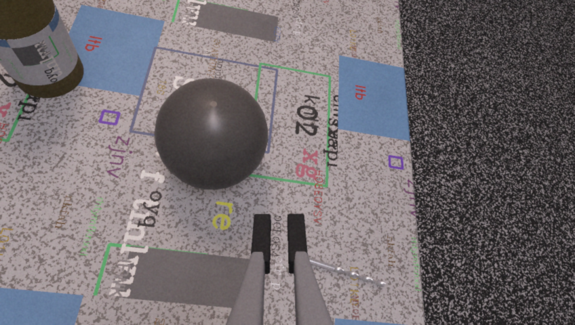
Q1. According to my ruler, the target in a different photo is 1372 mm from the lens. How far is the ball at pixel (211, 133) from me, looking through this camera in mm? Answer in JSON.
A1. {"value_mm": 197}

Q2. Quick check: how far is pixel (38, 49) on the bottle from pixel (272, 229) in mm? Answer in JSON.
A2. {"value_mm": 180}

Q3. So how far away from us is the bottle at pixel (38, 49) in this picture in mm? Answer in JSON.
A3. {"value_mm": 219}

